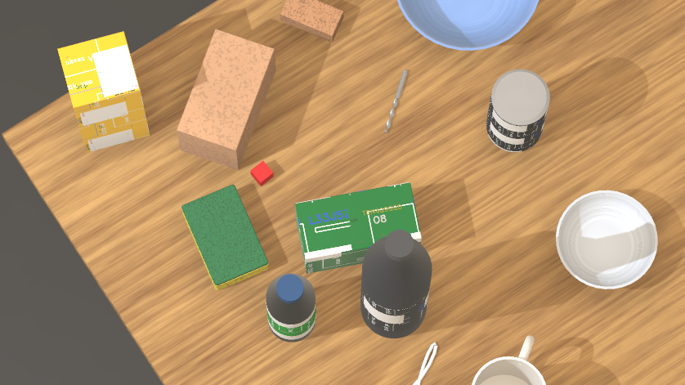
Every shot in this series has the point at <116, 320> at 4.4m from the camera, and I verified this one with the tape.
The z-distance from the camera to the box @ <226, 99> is 3.4m.
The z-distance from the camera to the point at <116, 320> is 4.4m.
